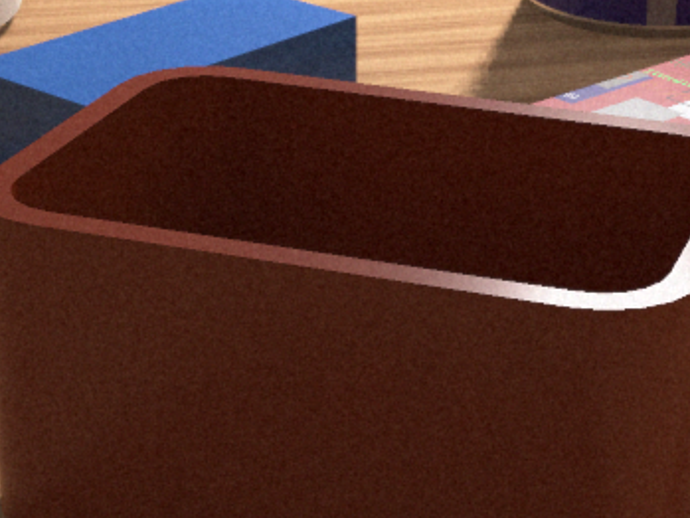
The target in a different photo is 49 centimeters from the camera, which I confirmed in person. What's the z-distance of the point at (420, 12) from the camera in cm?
59.4 cm

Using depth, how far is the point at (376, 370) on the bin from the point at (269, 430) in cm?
2.1 cm

